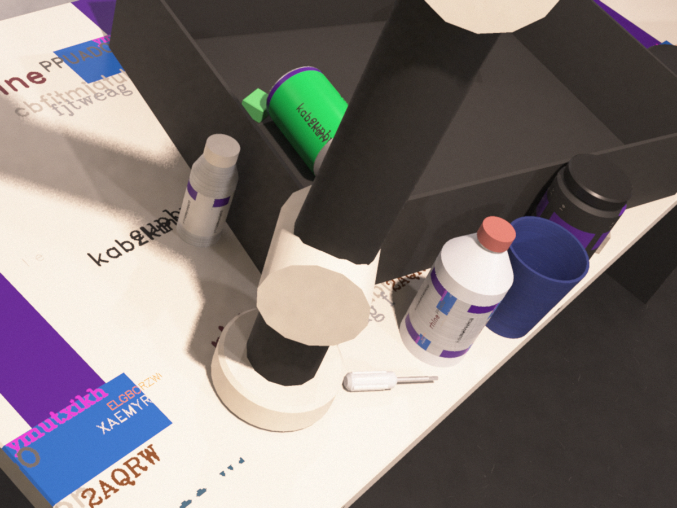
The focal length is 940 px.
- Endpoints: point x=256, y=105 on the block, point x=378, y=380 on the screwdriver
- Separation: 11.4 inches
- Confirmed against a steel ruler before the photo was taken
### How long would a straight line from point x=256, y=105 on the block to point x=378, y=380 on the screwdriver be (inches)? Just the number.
11.4

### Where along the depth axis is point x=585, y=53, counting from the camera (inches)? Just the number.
39.4

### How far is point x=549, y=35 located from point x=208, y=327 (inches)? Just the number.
22.8

